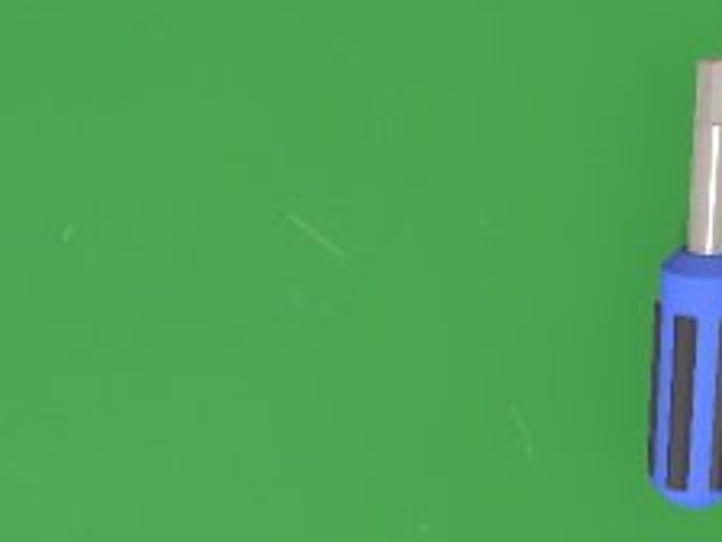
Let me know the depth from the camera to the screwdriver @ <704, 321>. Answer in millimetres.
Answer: 182mm.
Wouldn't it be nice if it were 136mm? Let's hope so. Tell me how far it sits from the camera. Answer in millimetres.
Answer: 182mm.
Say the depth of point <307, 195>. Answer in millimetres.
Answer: 195mm.
